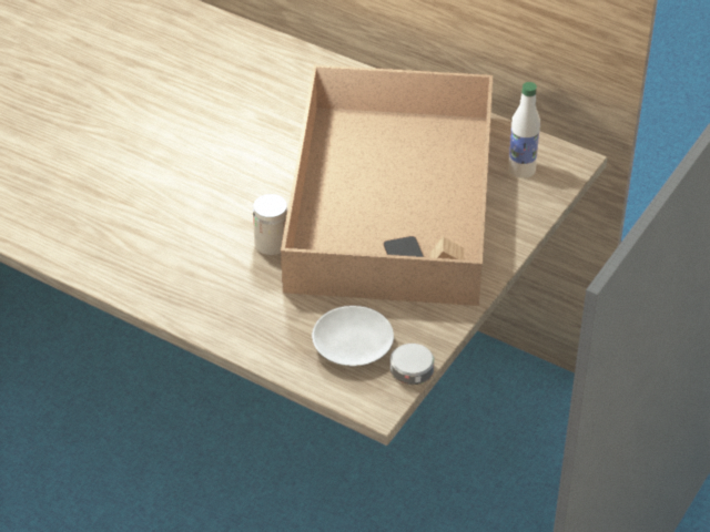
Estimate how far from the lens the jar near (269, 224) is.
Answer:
357 cm
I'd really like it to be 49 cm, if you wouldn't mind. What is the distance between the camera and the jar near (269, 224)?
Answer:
357 cm
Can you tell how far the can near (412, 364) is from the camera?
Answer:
338 cm
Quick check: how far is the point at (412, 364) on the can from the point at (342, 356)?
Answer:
15 cm
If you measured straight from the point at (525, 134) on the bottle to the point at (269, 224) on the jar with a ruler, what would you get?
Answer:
59 cm
